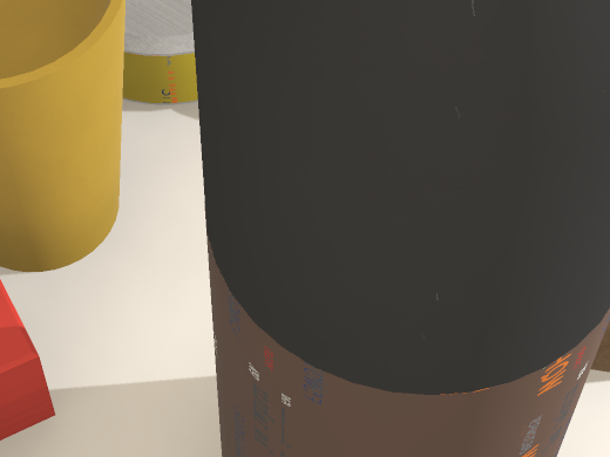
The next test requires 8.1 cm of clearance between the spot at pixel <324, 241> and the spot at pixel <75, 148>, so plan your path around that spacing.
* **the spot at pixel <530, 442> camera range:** 32.2 cm
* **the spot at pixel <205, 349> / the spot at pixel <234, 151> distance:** 21.9 cm
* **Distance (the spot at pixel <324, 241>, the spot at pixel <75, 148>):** 18.8 cm
